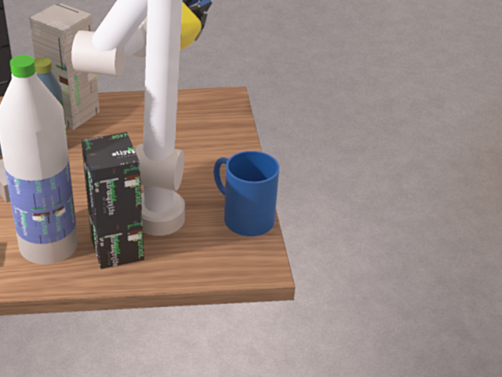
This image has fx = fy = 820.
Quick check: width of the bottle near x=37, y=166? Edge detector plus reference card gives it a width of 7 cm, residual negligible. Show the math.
Actual size = 7.0 cm, as given
There's nothing to calculate: the width is 7.0 cm.
